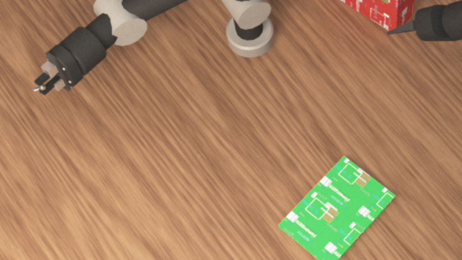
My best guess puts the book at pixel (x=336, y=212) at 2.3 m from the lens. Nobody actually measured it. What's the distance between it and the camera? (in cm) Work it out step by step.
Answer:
Physical span: about 12.4 cm
Edge pixels: (313, 189), (362, 234)
Span in pixels = sqrt((362 - 313)^2 + (234 - 189)^2) = 67 px
Focal length: about 960 px
Depth = focal length * physical span / span in pixels = 960 * 12.4 / 67 = 177.7 cm
